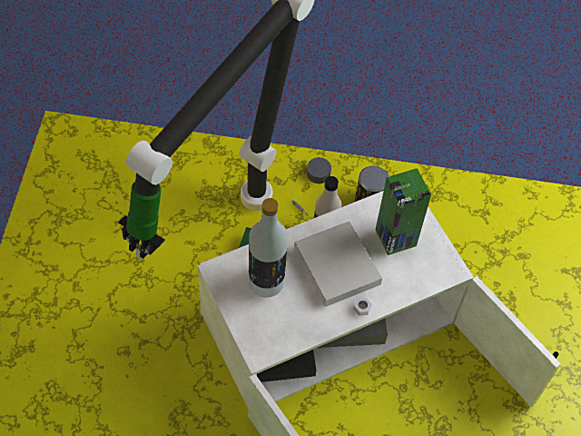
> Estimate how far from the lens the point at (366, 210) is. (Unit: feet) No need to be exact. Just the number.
8
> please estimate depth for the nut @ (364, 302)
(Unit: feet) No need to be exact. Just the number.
7
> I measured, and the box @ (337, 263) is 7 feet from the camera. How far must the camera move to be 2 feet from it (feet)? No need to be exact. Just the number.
5
